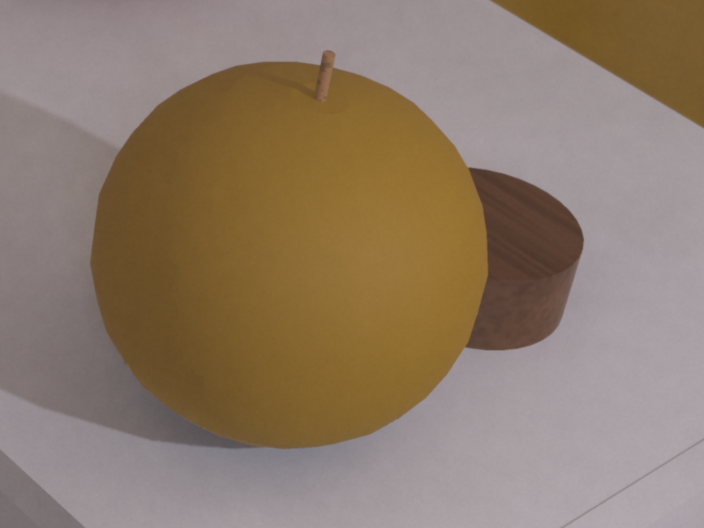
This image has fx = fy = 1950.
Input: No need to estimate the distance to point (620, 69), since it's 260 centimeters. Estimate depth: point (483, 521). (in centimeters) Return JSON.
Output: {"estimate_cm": 39.4}
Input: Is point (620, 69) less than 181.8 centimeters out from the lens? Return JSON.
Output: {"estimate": false}
